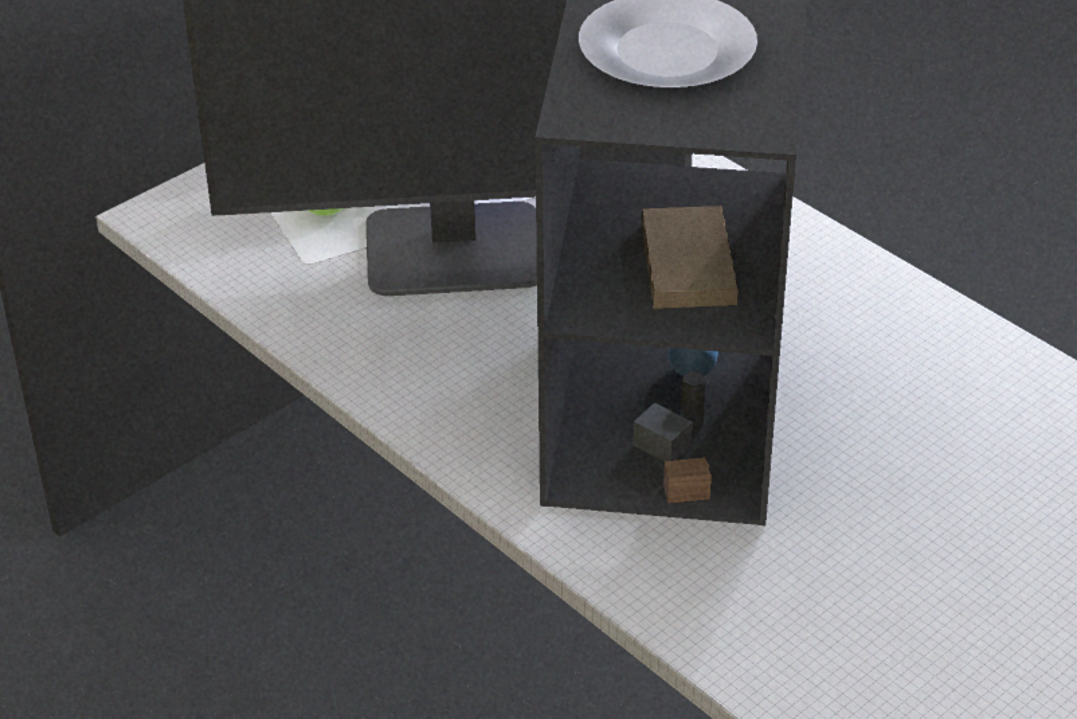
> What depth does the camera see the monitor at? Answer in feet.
8.2
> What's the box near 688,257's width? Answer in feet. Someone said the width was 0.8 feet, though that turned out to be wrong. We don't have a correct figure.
0.3
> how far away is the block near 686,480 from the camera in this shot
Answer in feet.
7.5
